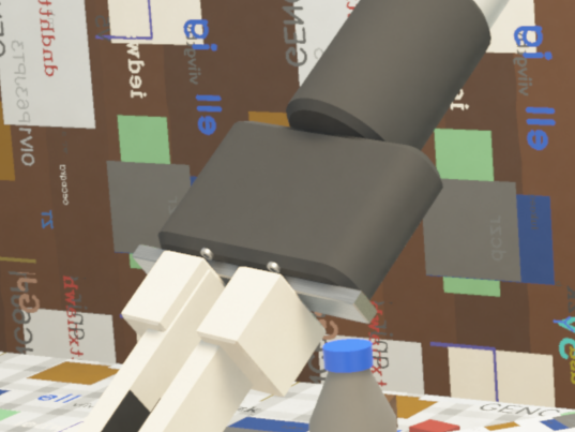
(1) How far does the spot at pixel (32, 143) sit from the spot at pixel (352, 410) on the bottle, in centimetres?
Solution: Approx. 100.9 centimetres
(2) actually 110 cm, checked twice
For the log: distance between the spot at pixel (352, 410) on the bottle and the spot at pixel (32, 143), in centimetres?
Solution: 110 centimetres
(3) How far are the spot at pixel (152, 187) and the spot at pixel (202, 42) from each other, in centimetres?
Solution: Approx. 16.6 centimetres
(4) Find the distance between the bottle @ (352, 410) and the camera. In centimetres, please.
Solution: Approx. 180.4 centimetres
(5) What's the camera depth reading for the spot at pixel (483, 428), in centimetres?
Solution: Approx. 213.7 centimetres
